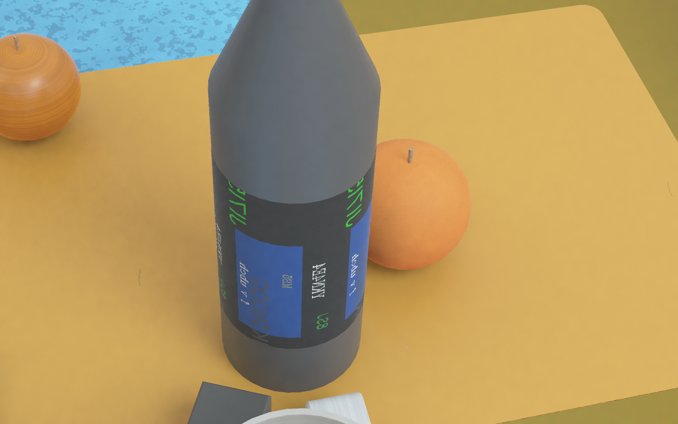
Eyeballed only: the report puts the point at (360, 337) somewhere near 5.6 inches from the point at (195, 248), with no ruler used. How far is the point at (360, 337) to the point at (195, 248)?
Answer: 4.5 inches
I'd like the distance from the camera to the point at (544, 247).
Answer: 29.4 inches
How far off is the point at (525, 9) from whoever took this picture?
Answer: 92.6 inches
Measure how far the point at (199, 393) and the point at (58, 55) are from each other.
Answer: 9.7 inches
